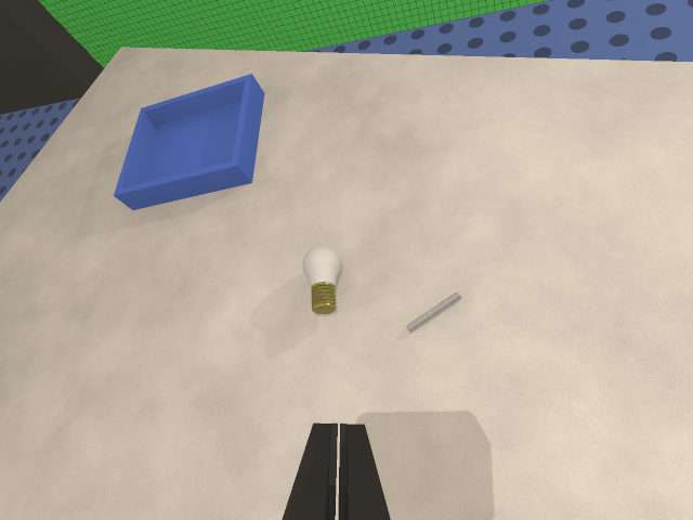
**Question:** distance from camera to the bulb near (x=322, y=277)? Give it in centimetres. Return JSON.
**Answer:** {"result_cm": 25.6}

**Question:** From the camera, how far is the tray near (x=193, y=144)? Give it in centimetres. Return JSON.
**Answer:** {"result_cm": 37.9}

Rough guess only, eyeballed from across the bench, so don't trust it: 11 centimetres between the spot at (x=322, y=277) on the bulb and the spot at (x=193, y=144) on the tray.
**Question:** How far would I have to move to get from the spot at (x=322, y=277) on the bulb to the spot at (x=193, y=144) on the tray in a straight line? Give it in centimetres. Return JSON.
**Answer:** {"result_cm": 19.9}

